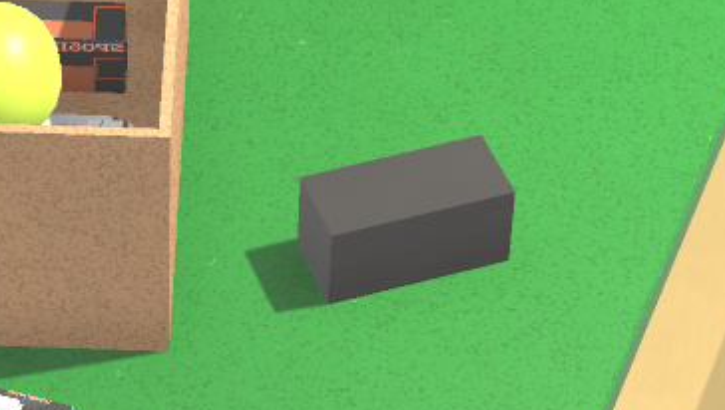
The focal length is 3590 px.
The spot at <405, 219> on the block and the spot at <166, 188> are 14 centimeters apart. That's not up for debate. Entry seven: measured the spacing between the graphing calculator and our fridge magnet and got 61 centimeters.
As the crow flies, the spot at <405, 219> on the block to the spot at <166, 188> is 14 centimeters.
